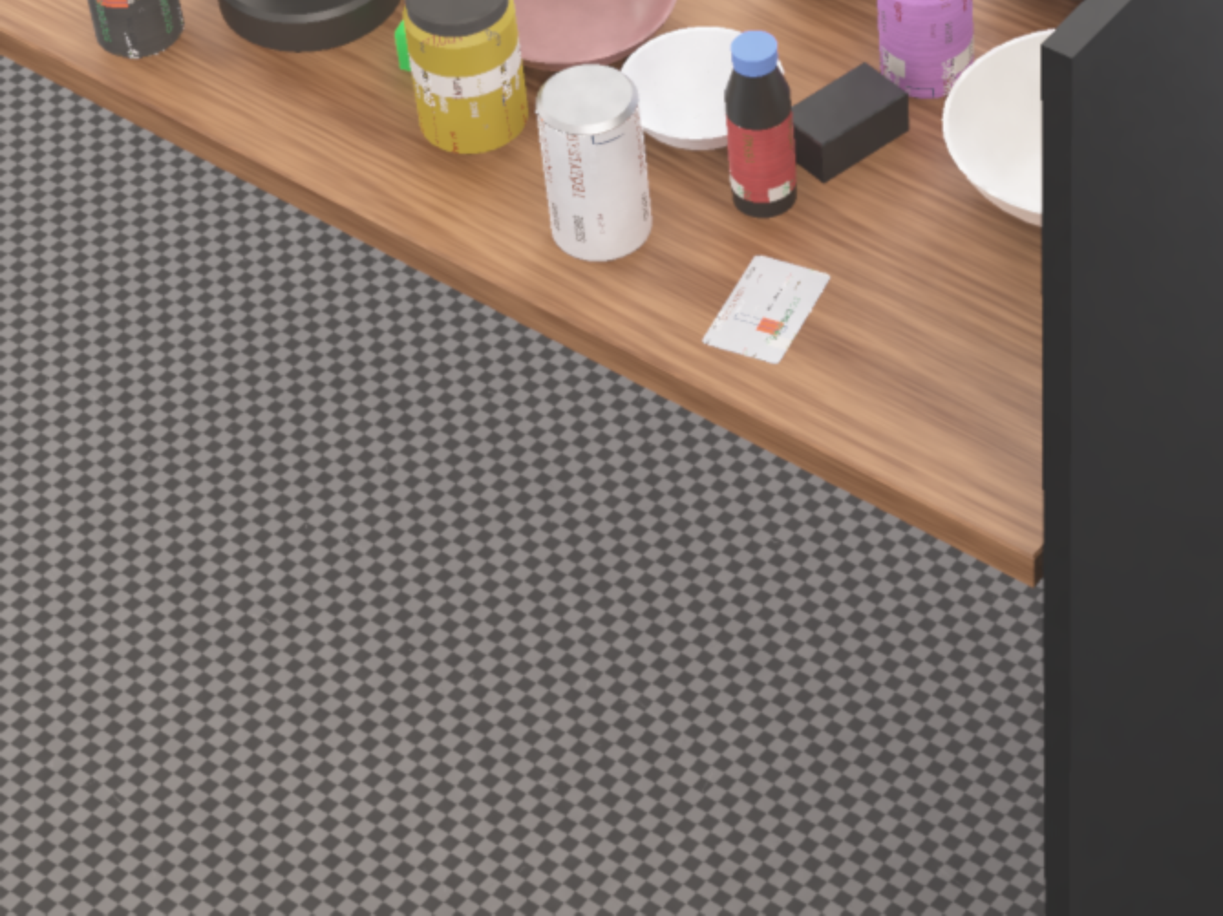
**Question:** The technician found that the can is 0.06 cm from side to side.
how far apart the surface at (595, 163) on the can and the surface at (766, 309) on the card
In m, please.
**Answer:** About 0.15 metres

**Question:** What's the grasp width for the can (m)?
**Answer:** 0.06 cm can't be right. It looks like about 0.06 metres.

